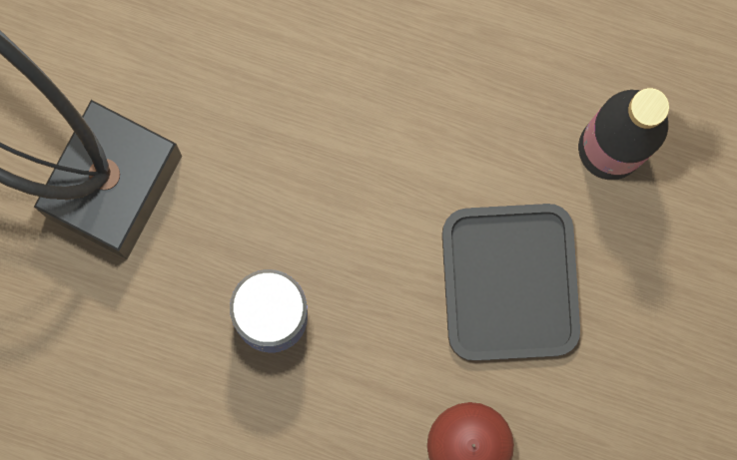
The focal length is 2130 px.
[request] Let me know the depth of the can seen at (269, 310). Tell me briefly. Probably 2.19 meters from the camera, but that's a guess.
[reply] About 1.81 meters.
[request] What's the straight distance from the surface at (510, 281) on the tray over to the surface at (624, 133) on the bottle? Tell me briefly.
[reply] I'd say 0.22 meters.
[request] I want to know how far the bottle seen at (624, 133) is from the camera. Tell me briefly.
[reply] The camera is 1.78 meters from the bottle seen at (624, 133).
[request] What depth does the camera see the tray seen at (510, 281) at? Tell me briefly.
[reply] Somewhere near 1.94 meters.
